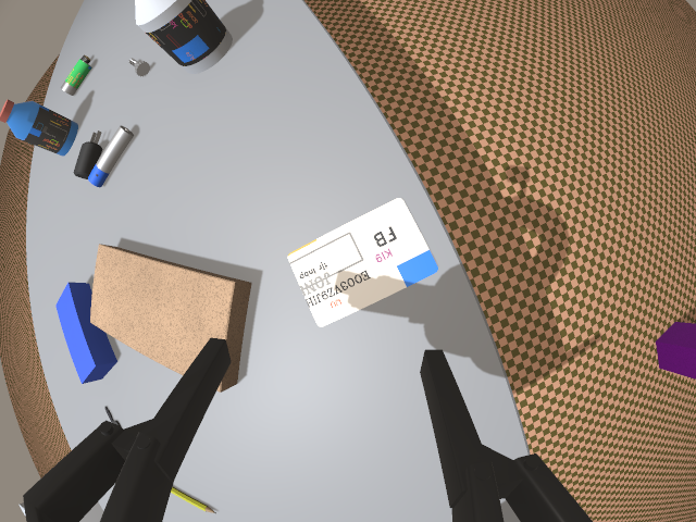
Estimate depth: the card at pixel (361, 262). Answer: 189 millimetres, roughly.
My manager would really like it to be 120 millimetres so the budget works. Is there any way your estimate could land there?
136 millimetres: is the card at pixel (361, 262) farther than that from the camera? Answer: yes
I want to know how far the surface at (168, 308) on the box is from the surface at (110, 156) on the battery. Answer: Roughly 195 millimetres.
